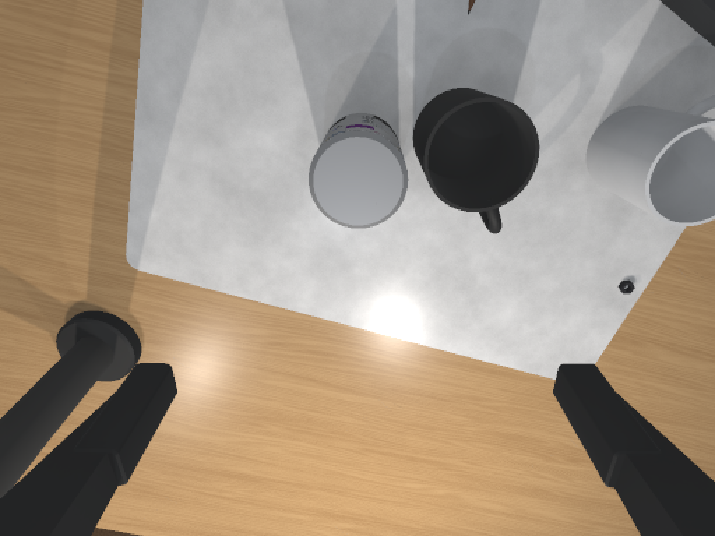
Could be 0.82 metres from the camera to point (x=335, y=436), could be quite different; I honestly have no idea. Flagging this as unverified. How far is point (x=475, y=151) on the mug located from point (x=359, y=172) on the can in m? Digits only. 0.15
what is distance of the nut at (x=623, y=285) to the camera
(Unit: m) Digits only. 0.47
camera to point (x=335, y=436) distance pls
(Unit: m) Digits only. 0.586
